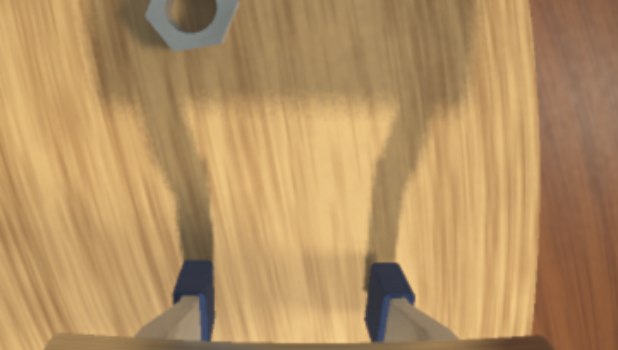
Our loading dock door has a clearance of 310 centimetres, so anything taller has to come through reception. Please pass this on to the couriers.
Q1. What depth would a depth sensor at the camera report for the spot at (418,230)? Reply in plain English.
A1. Depth: 18.9 centimetres.

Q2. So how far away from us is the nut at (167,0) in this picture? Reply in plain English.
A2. Depth: 14.6 centimetres.

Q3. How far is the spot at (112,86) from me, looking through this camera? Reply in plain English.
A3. It's roughly 16.3 centimetres from the lens.

